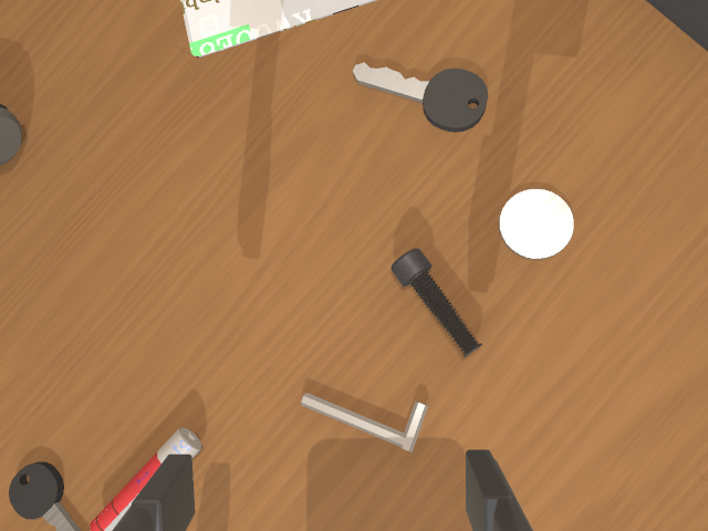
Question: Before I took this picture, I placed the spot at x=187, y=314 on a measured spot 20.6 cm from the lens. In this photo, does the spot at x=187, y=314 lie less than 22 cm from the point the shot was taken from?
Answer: yes

